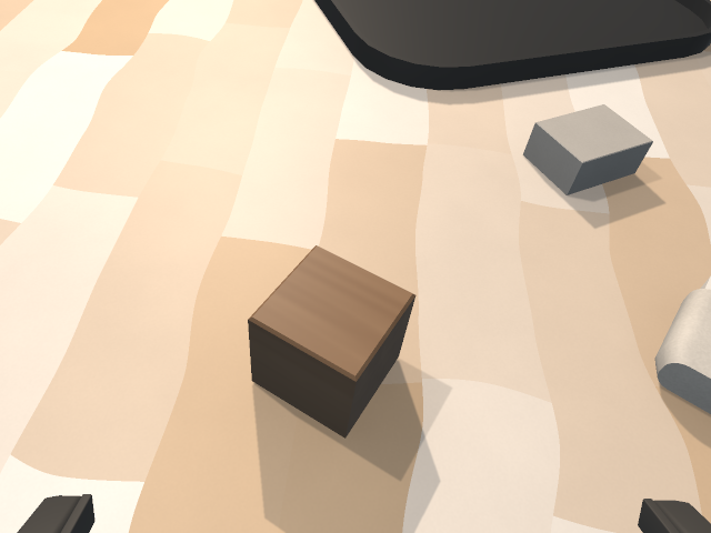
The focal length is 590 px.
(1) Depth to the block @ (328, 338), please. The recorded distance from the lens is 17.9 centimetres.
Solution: 17.9 centimetres.
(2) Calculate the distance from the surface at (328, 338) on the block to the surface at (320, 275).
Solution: 2.5 centimetres.
